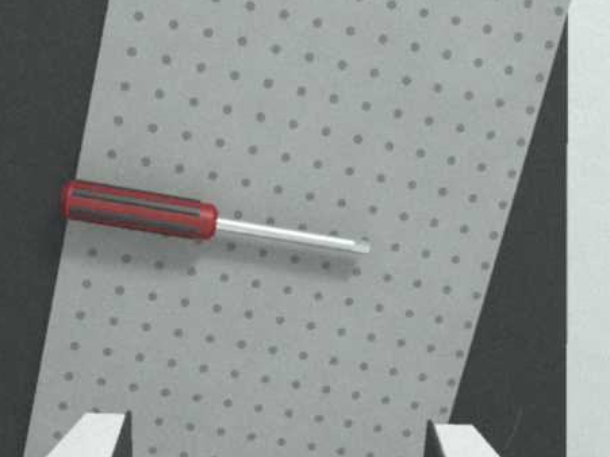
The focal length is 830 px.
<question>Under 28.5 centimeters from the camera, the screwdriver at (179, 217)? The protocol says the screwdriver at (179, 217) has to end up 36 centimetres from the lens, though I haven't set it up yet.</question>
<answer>No</answer>
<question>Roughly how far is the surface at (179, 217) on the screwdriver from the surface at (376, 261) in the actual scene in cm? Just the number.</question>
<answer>11.5</answer>
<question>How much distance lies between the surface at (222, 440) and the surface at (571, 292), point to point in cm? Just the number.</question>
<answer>116.8</answer>
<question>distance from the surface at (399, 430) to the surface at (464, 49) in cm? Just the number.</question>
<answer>22.1</answer>
